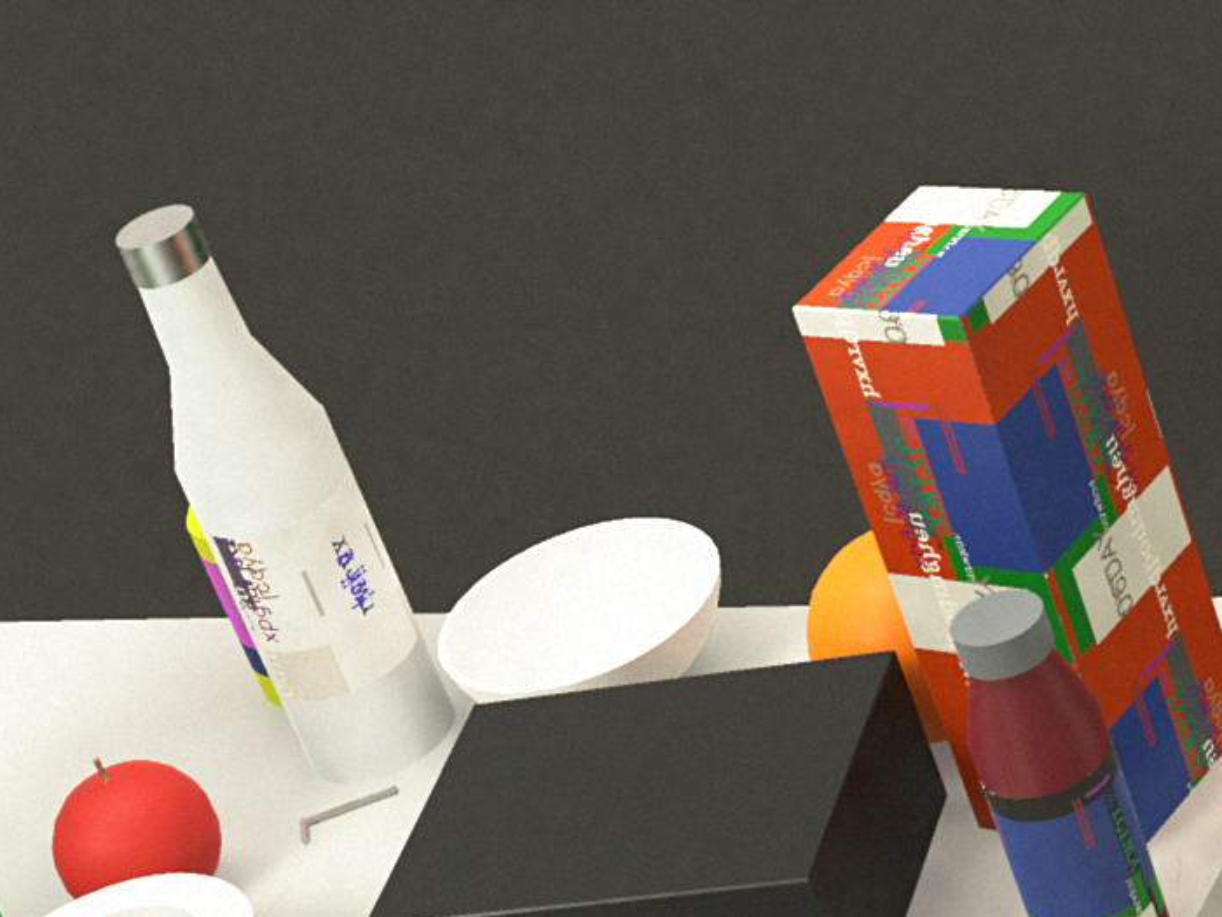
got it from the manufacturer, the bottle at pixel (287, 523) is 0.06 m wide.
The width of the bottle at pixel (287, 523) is 0.06 m.
